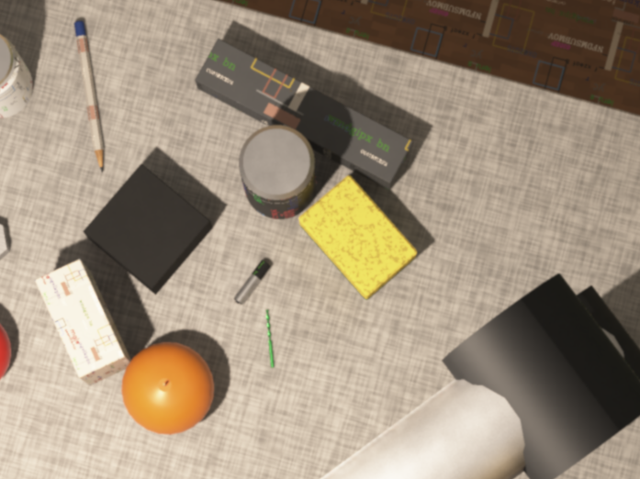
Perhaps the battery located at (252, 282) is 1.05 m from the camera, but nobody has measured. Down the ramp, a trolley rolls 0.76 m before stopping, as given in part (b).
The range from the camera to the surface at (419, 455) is 1.43 m.
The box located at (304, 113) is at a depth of 2.12 m.
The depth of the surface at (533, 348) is 1.42 m.
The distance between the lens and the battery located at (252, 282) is 2.13 m.
